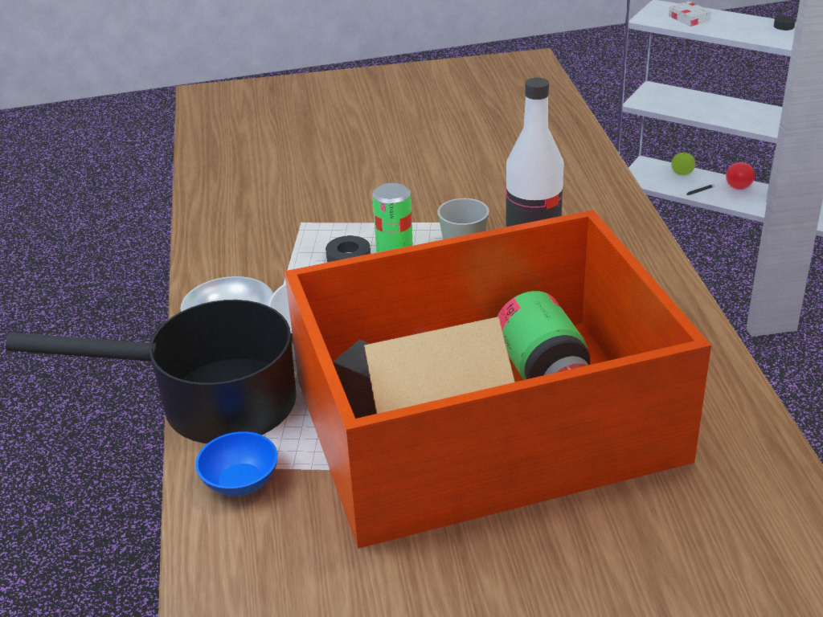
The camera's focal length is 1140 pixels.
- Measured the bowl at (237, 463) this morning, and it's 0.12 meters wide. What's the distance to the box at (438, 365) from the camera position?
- 1.65 meters
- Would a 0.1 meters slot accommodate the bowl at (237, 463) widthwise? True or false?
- False
